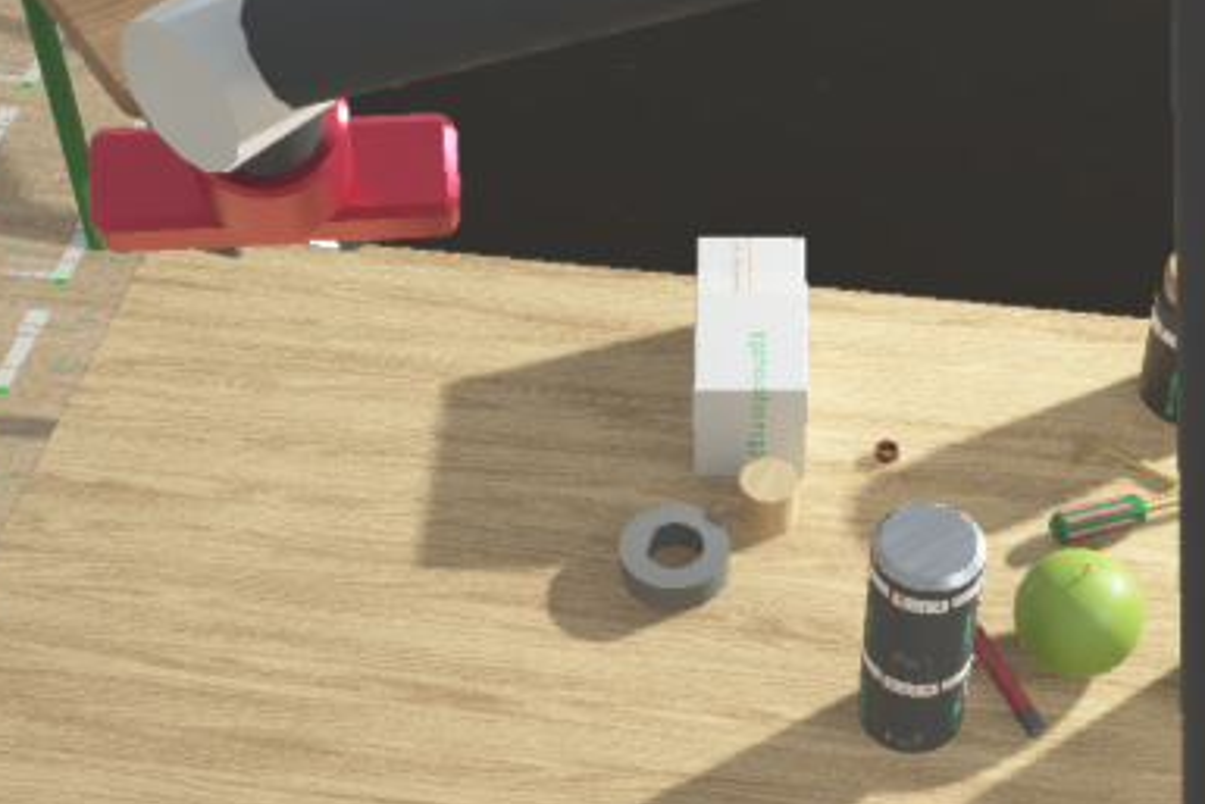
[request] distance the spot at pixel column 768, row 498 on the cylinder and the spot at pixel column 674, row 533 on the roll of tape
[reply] Measured in 3D, the distance from the spot at pixel column 768, row 498 on the cylinder to the spot at pixel column 674, row 533 on the roll of tape is 2 inches.
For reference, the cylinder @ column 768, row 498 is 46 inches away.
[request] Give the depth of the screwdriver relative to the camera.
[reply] The z-distance from the camera to the screwdriver is 46 inches.
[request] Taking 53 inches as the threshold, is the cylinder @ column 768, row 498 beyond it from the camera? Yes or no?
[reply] no
